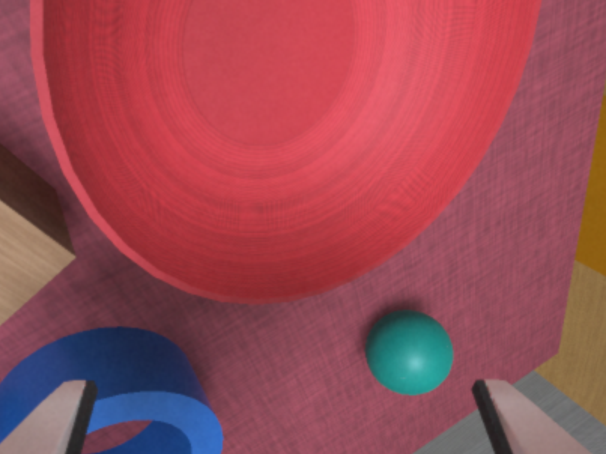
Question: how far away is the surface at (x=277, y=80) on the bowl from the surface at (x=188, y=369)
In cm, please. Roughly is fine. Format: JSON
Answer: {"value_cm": 15}

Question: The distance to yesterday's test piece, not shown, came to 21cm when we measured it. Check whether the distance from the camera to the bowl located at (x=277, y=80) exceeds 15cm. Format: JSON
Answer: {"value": true}

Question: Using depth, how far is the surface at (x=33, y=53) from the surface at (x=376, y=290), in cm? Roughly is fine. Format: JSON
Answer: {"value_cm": 25}

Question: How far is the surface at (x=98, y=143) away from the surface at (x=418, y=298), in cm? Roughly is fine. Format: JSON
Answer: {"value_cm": 26}

